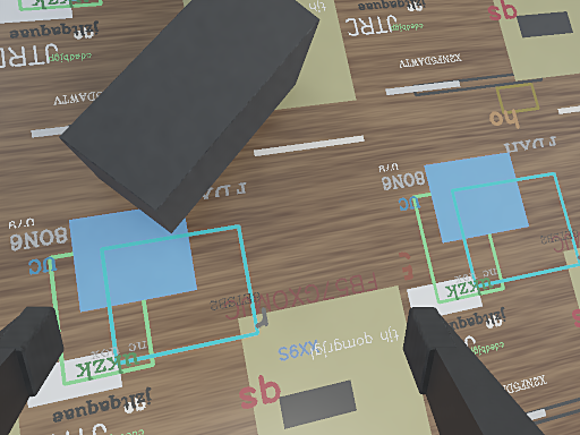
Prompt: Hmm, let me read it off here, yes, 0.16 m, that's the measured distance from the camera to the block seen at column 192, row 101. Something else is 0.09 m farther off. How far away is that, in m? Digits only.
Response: 0.25

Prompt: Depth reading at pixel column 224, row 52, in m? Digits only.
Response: 0.165

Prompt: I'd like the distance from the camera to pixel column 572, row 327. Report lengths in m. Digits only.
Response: 0.23

